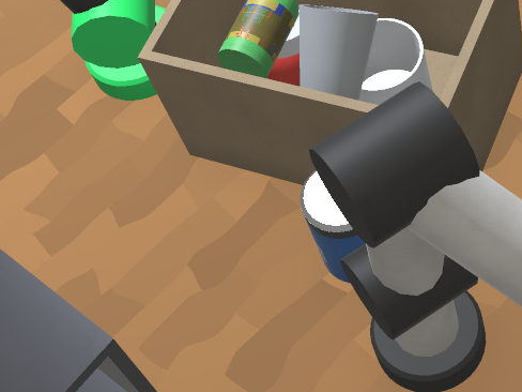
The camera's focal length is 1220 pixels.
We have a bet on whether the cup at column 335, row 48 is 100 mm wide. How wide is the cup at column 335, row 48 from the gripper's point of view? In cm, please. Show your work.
Distance ≈ 112.6 cm
Opposite edges: (299, 41), (368, 56)
Size in the image = √((368 − 299)² + (56 − 41)²) = 71 px
Physical size = distance × size in the image / focal length = 112.6 × 71 / 1220 = 6.6 cm
